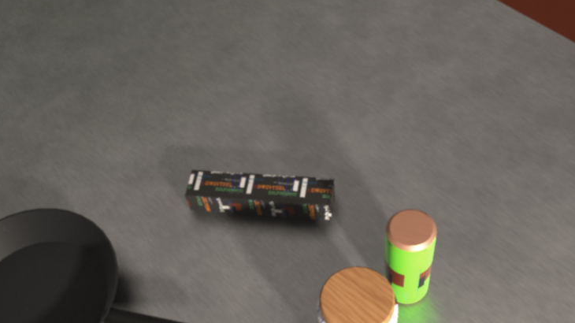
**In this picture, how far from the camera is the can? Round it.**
73 centimetres

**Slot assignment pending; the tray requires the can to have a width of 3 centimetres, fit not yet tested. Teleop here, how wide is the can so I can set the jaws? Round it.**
5 centimetres

